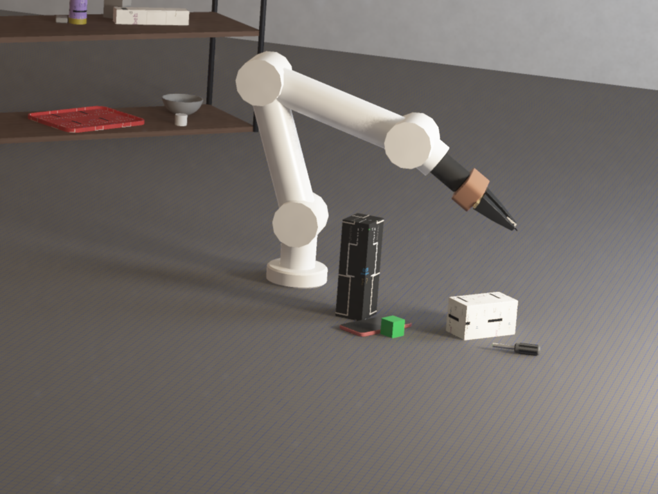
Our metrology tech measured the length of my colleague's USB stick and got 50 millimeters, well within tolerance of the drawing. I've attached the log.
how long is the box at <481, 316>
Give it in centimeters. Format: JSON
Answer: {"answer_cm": 14}
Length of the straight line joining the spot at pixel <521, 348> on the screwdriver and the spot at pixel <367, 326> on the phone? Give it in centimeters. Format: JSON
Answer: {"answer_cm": 33}
